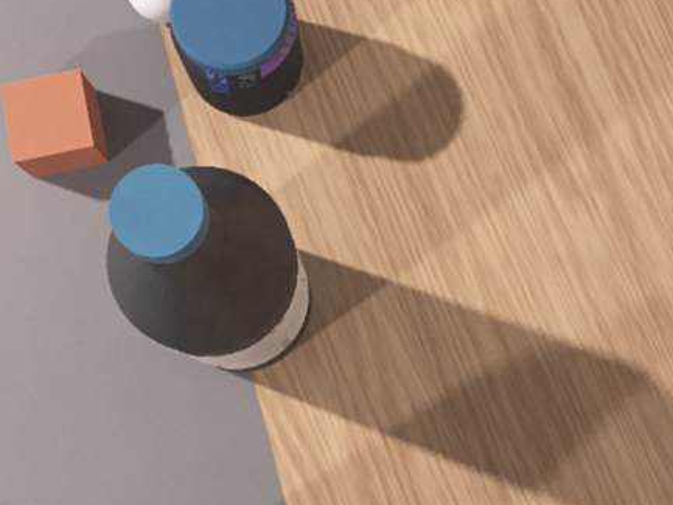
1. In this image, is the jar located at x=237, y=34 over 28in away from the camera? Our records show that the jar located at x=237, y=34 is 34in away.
Yep
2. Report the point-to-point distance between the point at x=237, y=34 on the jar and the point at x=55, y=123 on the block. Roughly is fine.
6in
